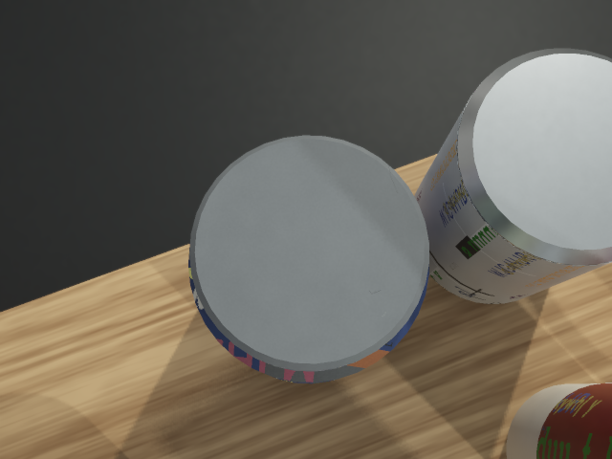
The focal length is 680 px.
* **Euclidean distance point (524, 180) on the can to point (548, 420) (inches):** 4.1
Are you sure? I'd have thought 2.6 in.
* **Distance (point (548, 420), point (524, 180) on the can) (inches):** 4.1
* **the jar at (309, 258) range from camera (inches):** 8.4
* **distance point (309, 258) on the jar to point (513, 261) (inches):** 2.8
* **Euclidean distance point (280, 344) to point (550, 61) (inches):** 5
